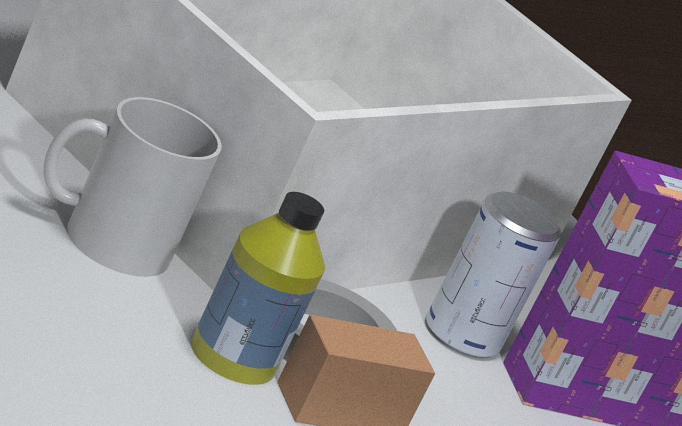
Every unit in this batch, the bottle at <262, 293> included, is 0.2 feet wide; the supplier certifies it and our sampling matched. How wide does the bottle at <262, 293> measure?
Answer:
0.2 feet
